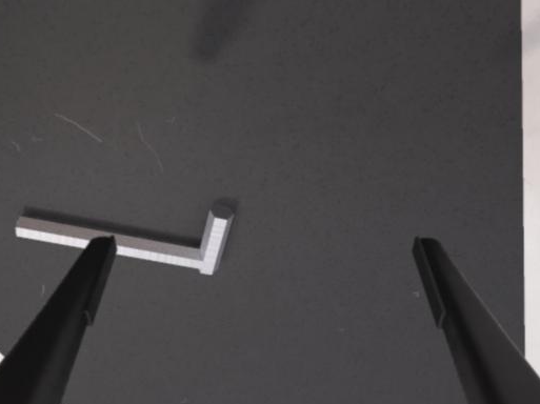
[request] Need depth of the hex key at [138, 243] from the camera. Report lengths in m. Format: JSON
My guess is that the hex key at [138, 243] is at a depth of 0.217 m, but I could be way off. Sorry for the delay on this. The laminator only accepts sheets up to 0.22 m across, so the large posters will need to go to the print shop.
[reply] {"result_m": 0.196}
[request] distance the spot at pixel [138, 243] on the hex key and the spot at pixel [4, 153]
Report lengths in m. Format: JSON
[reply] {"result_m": 0.058}
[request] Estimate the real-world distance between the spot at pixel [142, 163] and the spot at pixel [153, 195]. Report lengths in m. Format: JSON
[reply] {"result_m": 0.015}
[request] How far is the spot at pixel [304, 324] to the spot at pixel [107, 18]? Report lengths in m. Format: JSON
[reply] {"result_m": 0.158}
